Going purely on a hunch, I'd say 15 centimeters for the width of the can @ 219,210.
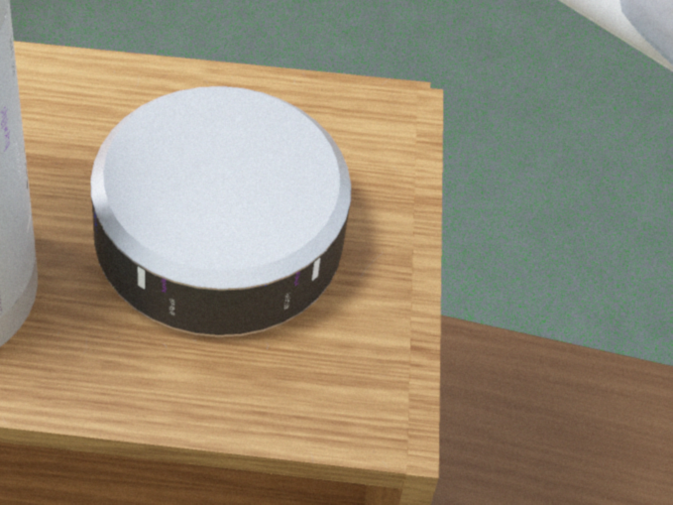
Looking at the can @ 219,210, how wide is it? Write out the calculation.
Distance ≈ 47.3 cm
Endpoints: (92, 211), (348, 211)
Apparent size = 348 - 92 = 256 px
Focal length ≈ 1470 px
Actual size = distance × apparent size / focal length = 47.3 × 256 / 1470 = 8.2 cm
